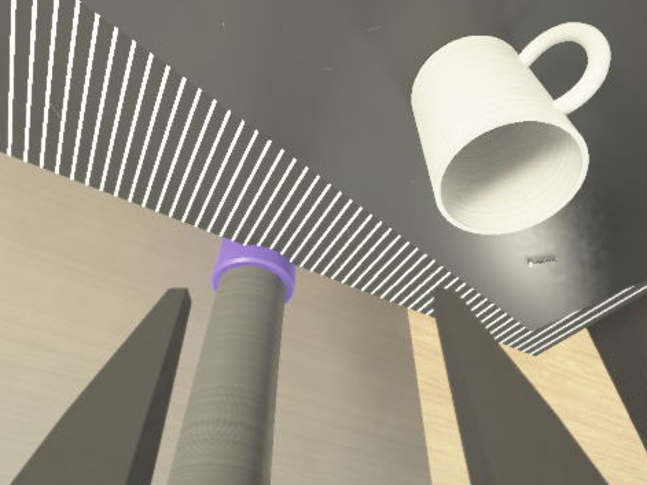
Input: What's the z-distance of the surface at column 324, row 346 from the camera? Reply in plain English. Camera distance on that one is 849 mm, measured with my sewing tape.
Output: I'll go with the given 849 mm.
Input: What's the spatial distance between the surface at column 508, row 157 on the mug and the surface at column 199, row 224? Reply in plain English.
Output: I get 326 mm.
